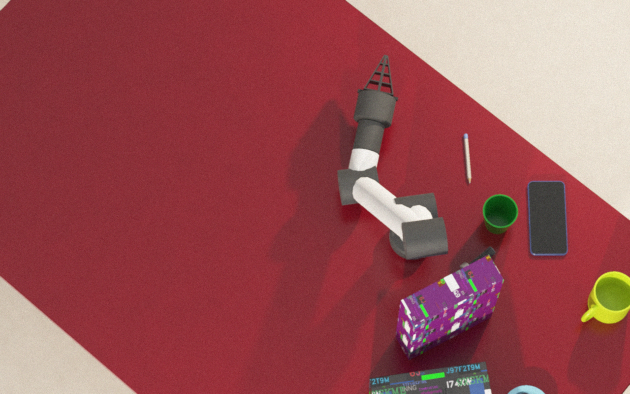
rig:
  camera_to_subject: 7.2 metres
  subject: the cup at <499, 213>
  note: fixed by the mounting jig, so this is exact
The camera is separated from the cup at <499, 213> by 7.2 metres.
